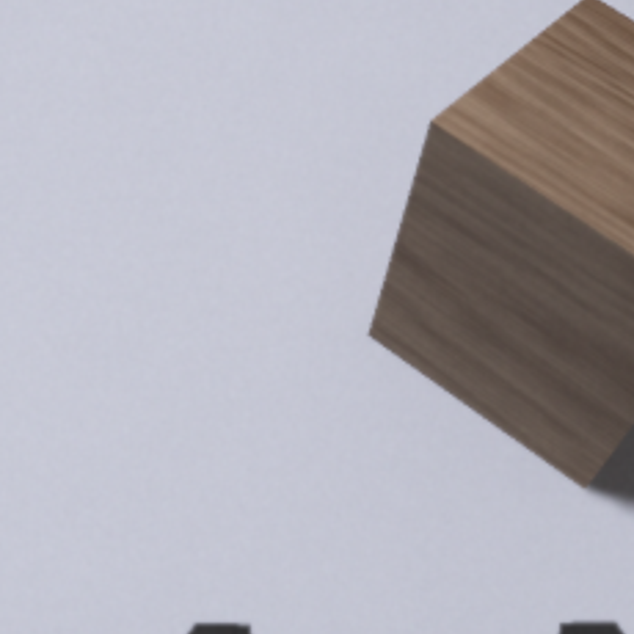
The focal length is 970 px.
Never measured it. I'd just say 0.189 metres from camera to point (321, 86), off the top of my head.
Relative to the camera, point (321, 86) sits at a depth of 0.209 metres.
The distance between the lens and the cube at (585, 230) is 0.127 metres.
